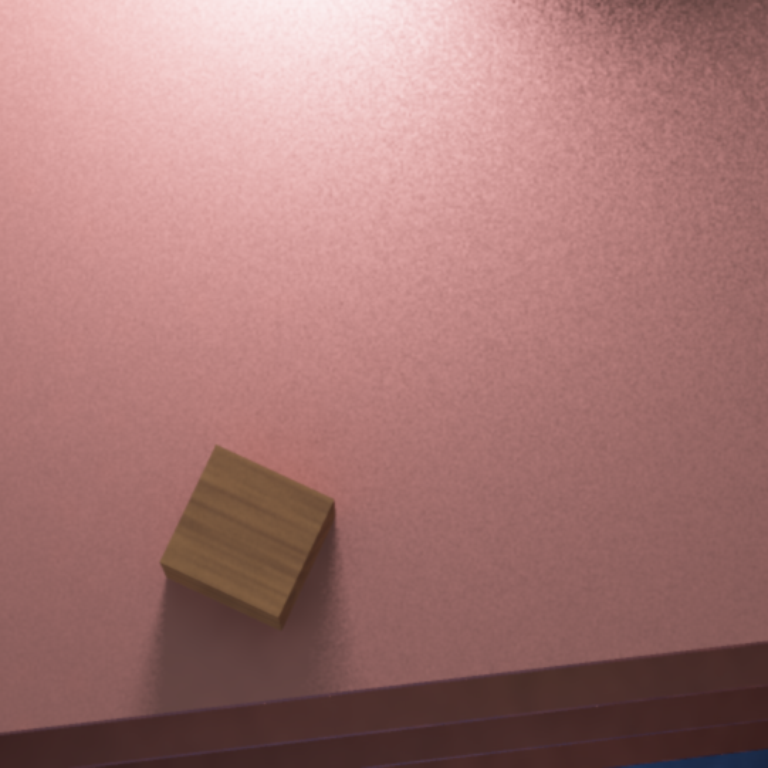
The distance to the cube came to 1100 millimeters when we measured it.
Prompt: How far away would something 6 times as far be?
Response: It works out to 6600 millimeters.

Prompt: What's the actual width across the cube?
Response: 34 millimeters wide.

